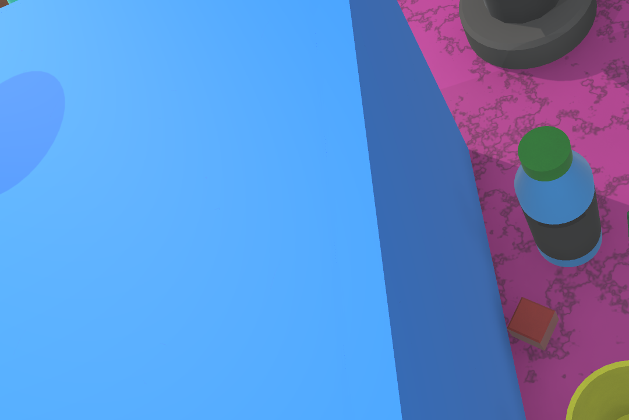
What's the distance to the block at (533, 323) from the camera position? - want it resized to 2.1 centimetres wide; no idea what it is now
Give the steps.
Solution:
Real size ≈ 3.0 cm
Edge pixels: (513, 314), (553, 332)
Size in pixels = sqrt((553 - 513)^2 + (332 - 314)^2) = 44 px
Focal length ≈ 650 px
Depth = focal length * real size / size in pixels = 650 * 3.0 / 44 = 44.3 cm
